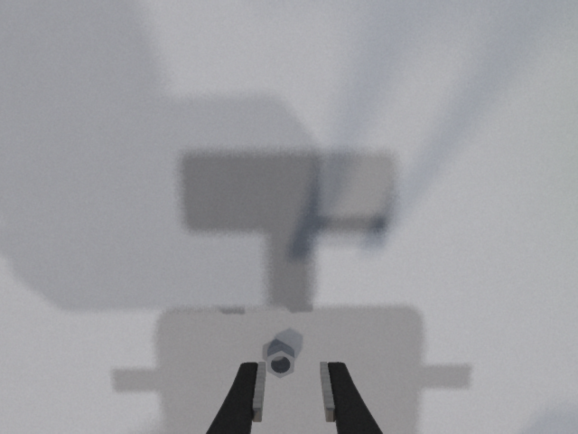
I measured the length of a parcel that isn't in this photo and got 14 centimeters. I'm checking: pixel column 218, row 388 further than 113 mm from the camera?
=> yep
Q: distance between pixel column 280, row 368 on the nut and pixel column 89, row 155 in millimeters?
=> From pixel column 280, row 368 on the nut to pixel column 89, row 155 it is 97 mm.
